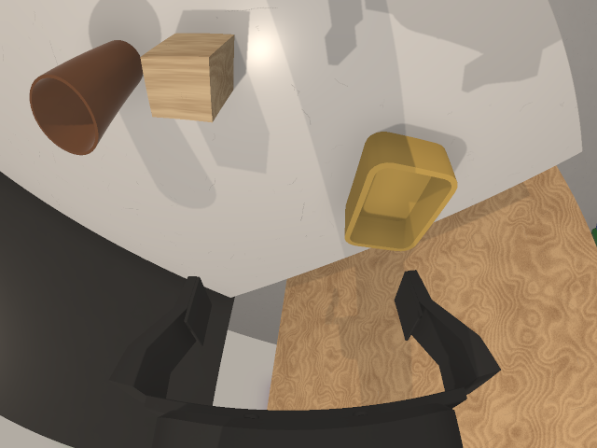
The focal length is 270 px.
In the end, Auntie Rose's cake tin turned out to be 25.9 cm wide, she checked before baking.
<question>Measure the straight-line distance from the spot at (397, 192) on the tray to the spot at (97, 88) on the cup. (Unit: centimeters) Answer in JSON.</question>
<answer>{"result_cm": 30.6}</answer>
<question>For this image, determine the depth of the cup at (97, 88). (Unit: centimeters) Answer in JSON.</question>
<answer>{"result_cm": 14.1}</answer>
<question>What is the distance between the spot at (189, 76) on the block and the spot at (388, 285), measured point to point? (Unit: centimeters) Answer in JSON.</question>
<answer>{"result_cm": 54.1}</answer>
